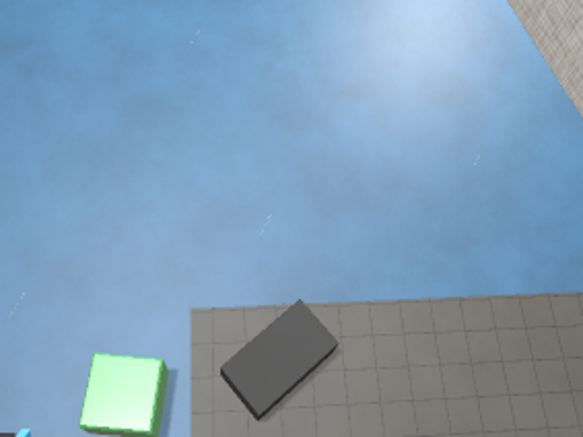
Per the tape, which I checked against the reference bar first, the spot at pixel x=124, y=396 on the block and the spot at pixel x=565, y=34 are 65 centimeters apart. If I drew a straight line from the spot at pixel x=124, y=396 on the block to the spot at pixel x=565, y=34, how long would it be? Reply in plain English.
The Euclidean distance from the spot at pixel x=124, y=396 on the block to the spot at pixel x=565, y=34 measures 65 centimeters.

